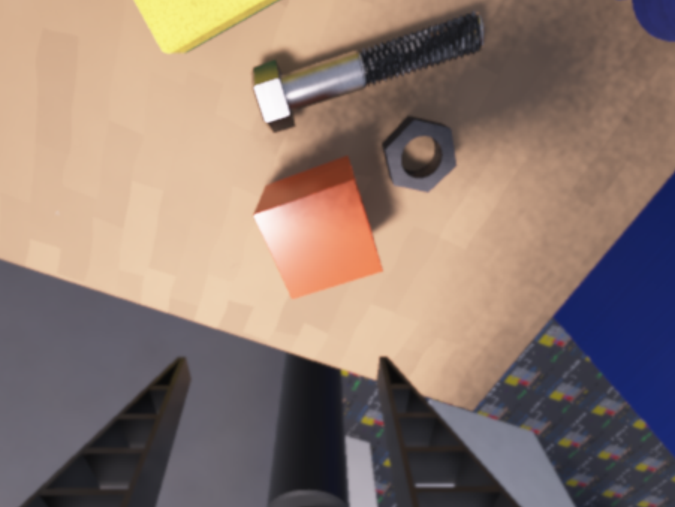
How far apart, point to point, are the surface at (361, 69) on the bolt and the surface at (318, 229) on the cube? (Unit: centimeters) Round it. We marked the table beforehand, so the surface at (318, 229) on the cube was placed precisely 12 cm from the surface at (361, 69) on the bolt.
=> 12 cm
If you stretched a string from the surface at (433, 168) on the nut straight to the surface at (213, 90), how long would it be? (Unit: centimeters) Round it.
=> 20 cm
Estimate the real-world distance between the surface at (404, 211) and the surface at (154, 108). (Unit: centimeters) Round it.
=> 24 cm
